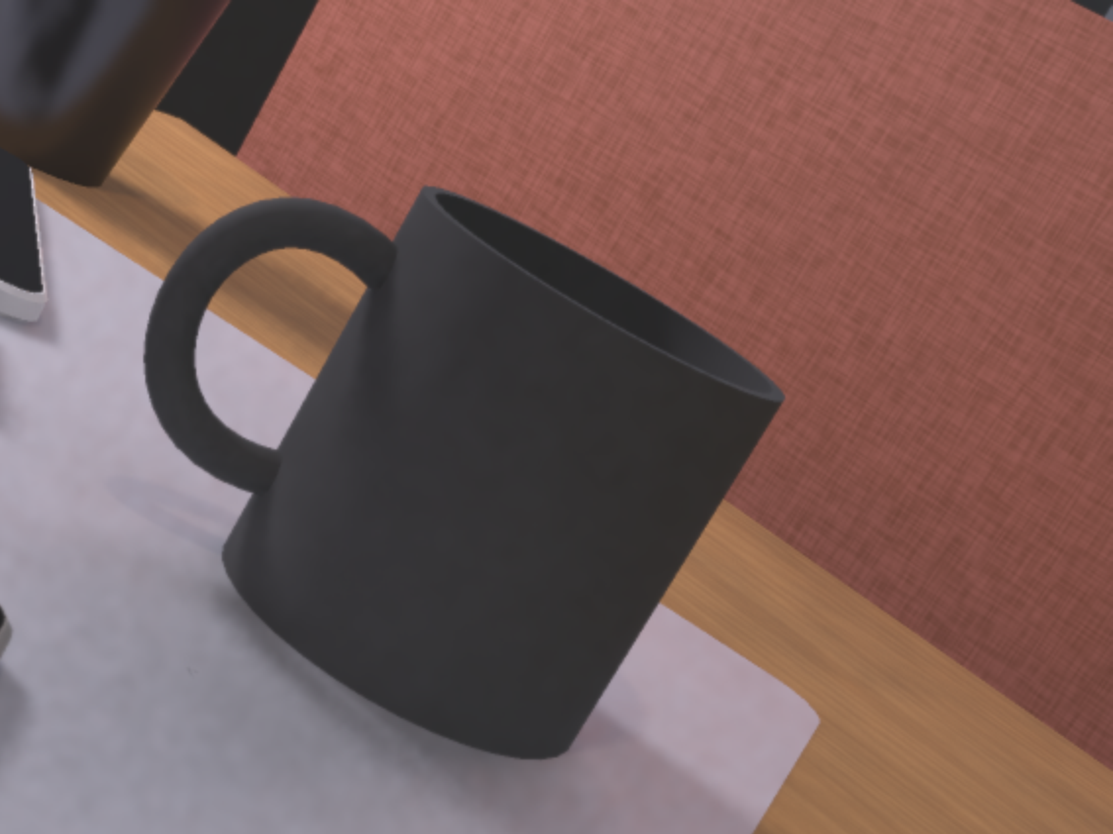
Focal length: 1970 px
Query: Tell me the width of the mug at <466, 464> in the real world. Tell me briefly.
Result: roughly 4.5 inches
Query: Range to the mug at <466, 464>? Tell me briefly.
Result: Its depth is about 14.3 inches.
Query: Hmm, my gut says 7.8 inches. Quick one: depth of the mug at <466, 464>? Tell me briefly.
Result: 14.3 inches.
